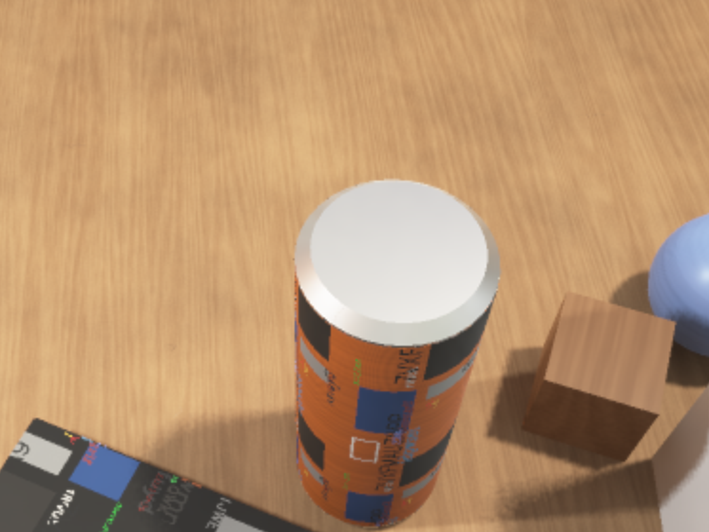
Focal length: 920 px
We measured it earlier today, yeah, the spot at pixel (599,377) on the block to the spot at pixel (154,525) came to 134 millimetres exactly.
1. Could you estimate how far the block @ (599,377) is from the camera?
about 268 millimetres
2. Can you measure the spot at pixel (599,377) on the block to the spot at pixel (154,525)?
134 millimetres
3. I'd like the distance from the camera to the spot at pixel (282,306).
about 316 millimetres
